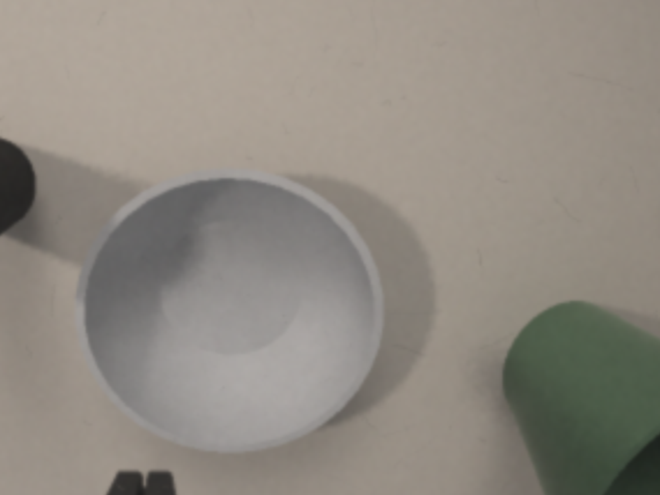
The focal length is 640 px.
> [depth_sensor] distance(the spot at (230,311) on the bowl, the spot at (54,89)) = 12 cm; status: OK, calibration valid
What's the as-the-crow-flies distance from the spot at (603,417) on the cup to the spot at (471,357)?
It comes to 9.7 cm.
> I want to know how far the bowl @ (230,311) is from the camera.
26.9 cm from the camera.
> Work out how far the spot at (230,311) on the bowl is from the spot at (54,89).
You said it's 12 cm.
